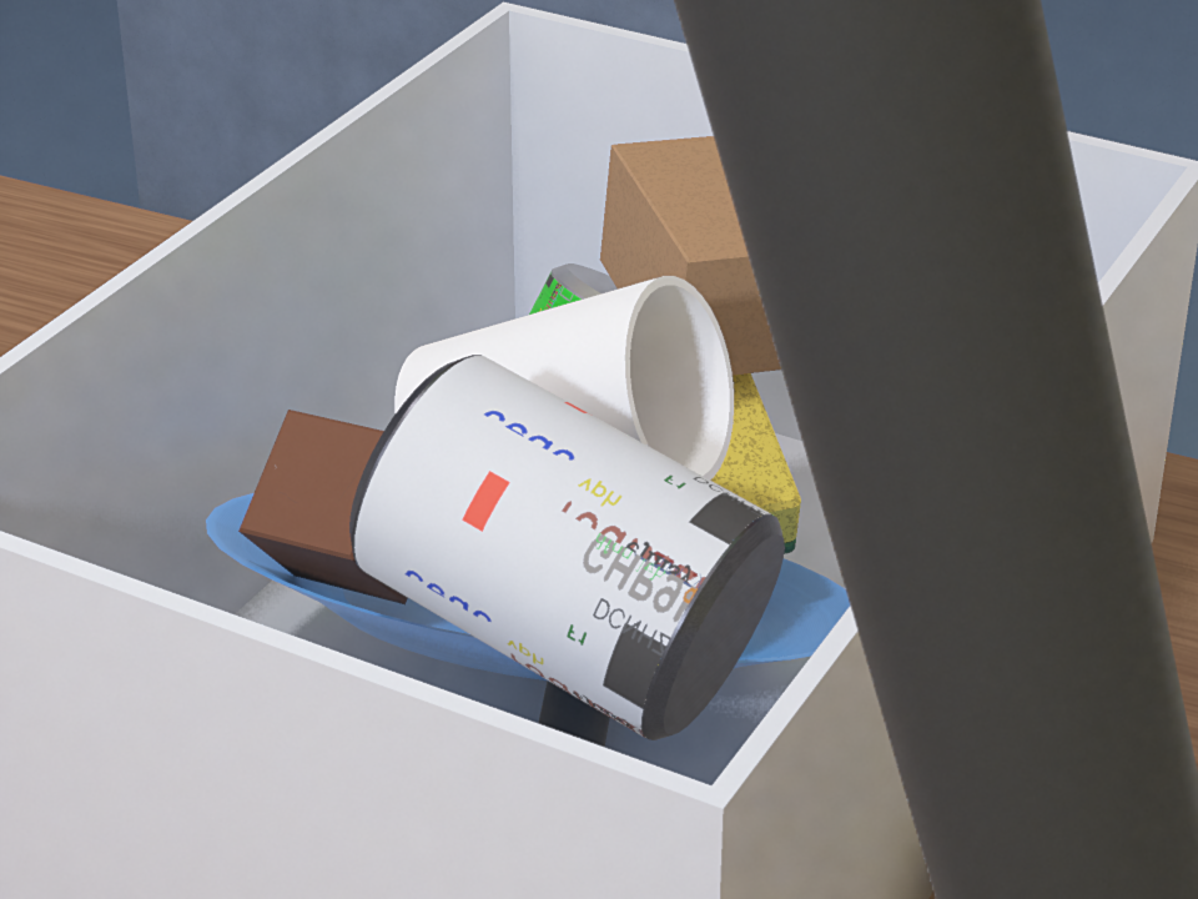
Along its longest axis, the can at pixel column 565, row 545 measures 12.5 cm.
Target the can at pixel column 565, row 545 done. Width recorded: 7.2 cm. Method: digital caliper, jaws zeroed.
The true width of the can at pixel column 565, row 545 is 7.2 cm.
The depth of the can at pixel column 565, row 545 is 70.7 cm.
